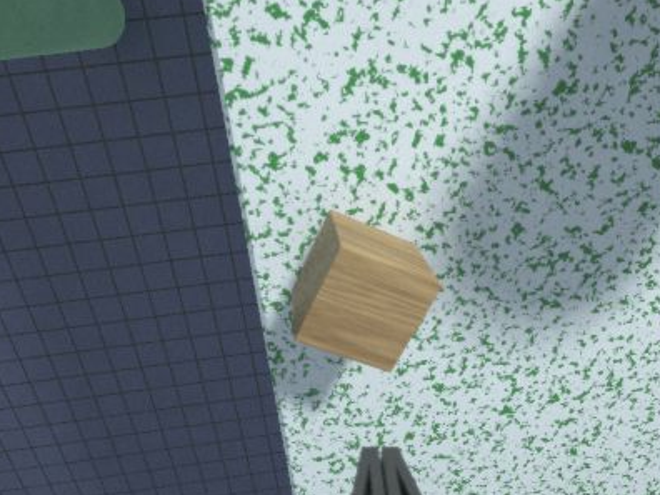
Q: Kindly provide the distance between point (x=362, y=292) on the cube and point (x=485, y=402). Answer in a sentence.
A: The segment joining point (x=362, y=292) on the cube and point (x=485, y=402) has a length of 10.5 centimetres.
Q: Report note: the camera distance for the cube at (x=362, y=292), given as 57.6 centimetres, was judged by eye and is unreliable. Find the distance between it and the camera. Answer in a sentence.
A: The distance from the camera to the cube at (x=362, y=292) is 15.7 centimetres.
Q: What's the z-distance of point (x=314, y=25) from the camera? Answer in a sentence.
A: Point (x=314, y=25) sits 16.1 centimetres from the camera.
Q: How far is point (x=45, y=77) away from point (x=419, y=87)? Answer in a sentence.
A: Taking depth into account, point (x=45, y=77) and point (x=419, y=87) are 78.1 centimetres apart.
